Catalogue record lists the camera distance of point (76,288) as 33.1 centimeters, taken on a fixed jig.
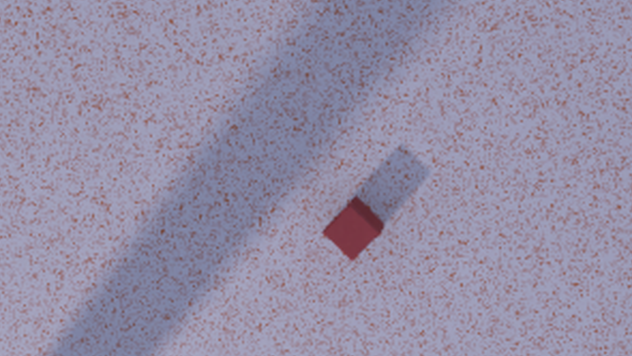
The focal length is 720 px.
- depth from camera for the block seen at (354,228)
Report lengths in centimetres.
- 28.5 centimeters
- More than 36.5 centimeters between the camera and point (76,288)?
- no
